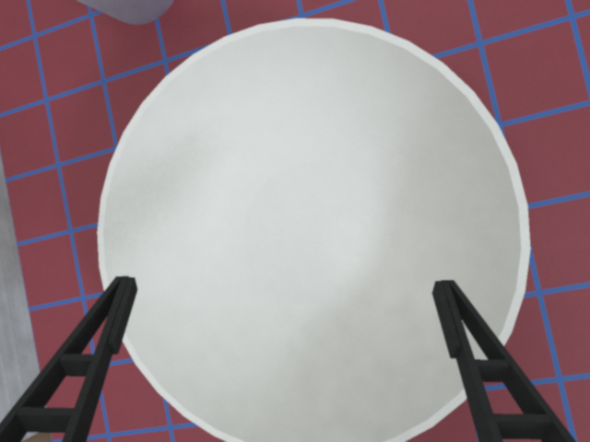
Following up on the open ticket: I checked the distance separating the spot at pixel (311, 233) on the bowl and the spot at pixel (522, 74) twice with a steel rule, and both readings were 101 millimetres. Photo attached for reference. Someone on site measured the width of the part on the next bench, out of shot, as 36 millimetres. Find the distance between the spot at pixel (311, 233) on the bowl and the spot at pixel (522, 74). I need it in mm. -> 101 millimetres.
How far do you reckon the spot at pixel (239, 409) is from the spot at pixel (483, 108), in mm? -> Around 133 millimetres.
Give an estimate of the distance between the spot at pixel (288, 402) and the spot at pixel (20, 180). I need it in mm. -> Around 170 millimetres.
